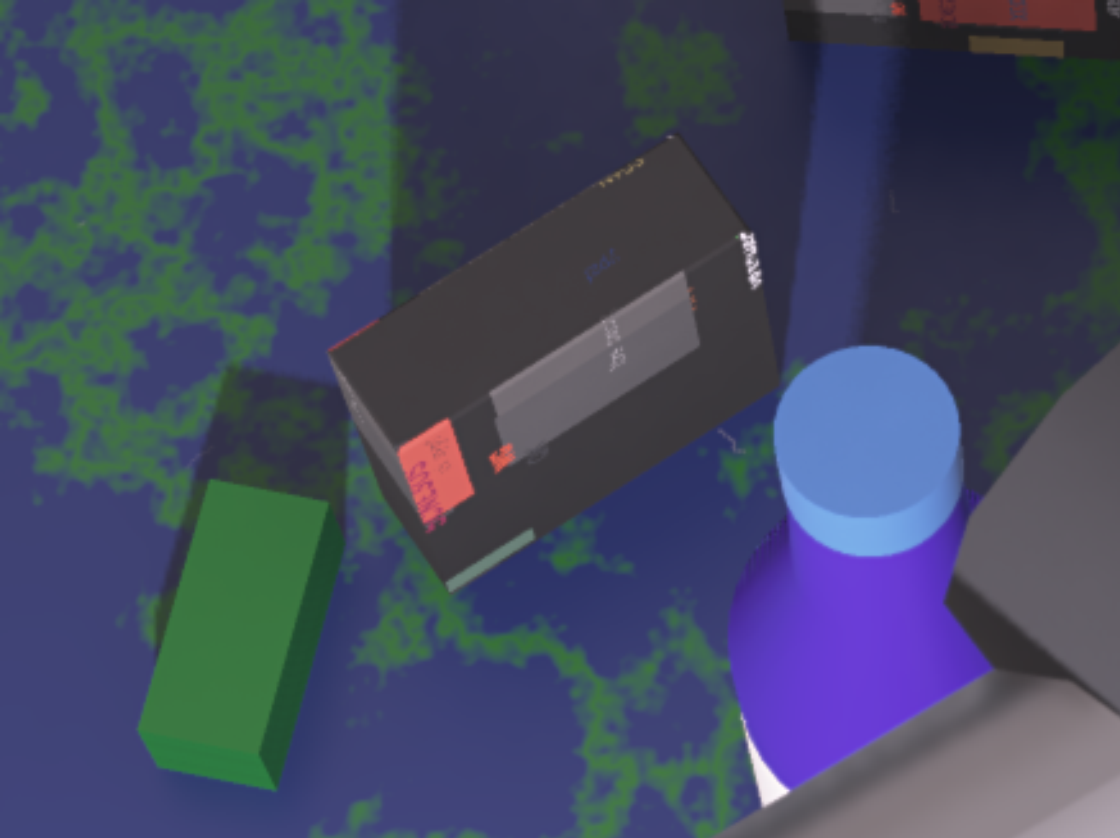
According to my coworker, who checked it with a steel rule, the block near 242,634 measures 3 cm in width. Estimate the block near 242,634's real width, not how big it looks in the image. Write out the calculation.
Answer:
Actual size = 3.0 cm (from the question)
No estimate is needed, so the answer is 3.0 cm.
